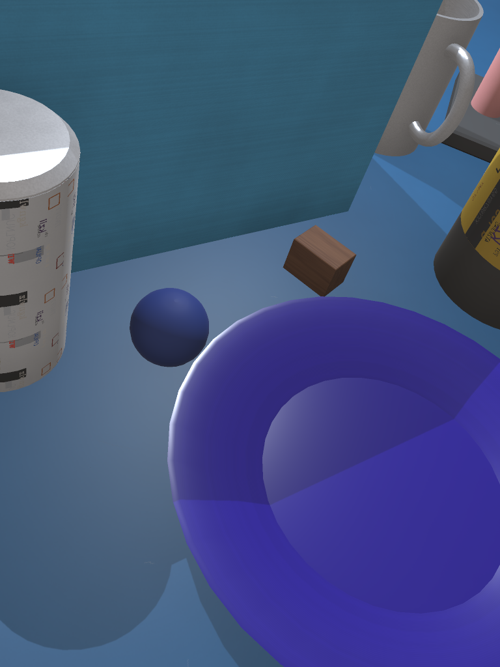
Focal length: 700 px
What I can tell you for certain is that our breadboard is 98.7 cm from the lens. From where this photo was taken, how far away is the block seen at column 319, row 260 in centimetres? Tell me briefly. Estimated at 40.9 centimeters.
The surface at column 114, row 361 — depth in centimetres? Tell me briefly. That's 35.4 centimeters.
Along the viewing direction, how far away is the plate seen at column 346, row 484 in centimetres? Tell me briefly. 33.5 centimeters from the camera.
